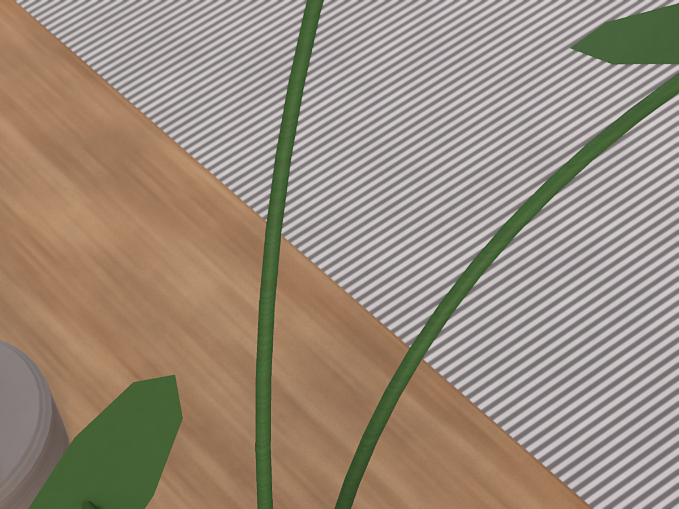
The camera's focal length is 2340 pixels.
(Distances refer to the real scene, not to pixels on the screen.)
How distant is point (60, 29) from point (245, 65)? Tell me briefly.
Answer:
The 3D distance between point (245, 65) and point (60, 29) comes to 23.7 cm.
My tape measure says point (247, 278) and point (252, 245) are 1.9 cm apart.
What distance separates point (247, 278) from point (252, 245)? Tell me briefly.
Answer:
Between point (247, 278) and point (252, 245), the distance is 1.9 cm.
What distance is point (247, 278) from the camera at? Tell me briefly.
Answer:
The camera sees point (247, 278) at a depth of 94.7 cm.
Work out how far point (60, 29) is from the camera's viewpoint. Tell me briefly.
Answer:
The depth of point (60, 29) is 235.9 cm.
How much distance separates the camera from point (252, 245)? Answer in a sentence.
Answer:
Relative to the camera, point (252, 245) sits at a depth of 96 cm.
